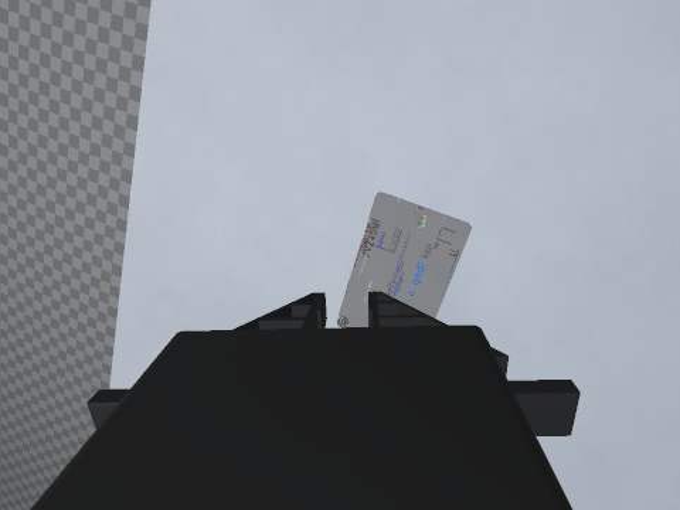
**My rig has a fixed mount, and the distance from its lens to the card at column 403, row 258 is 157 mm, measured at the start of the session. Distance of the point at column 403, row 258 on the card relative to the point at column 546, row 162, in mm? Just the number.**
63

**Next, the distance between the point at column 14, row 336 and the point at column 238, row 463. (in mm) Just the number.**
1445

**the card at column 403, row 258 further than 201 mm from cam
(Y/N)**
N

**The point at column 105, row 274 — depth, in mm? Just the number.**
988

